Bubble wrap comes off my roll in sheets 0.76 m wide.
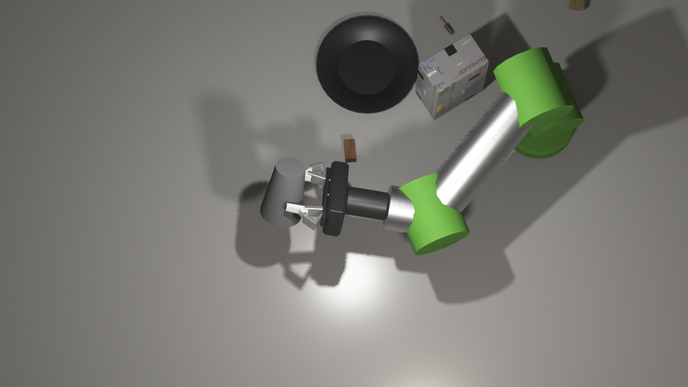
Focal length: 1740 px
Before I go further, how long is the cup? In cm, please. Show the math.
Distance from the camera ~ 274.0 cm
Opposite edges: (279, 226), (286, 156)
Span in pixels = sqrt((286 - 279)**2 + (226 - 156)**2) = 70 px
Actual span = distance from the camera * span in pixels / focal length = 274.0 * 70 / 1740 = 11.0 cm
